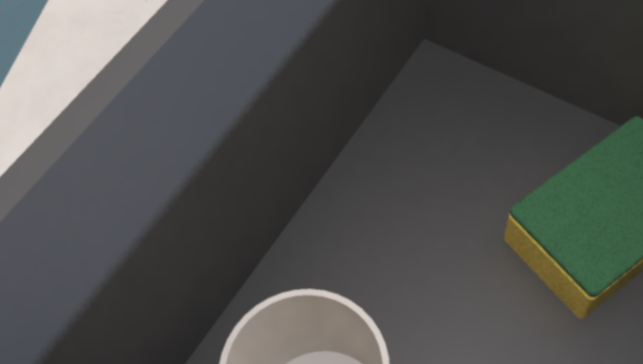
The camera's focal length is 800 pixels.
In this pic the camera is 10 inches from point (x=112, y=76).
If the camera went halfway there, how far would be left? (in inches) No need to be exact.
5 inches.
